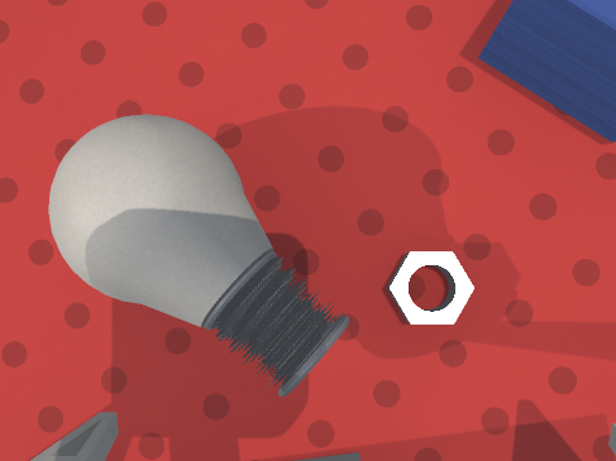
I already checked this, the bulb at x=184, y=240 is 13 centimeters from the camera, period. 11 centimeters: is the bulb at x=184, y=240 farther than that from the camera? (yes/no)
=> yes
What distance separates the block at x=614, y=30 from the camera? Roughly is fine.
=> The depth is 12 centimeters.
